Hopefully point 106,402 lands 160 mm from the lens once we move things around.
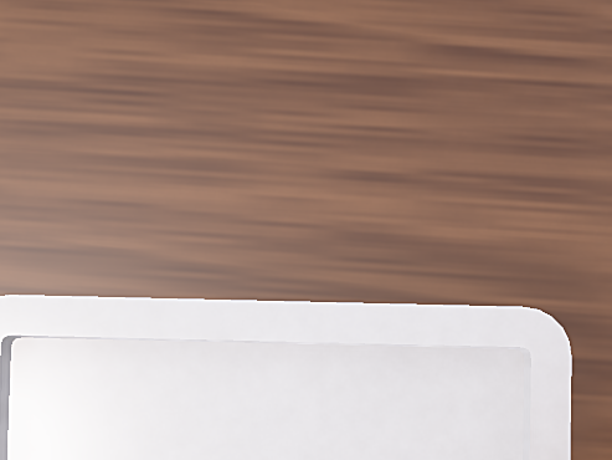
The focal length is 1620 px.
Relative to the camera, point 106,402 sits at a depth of 266 mm.
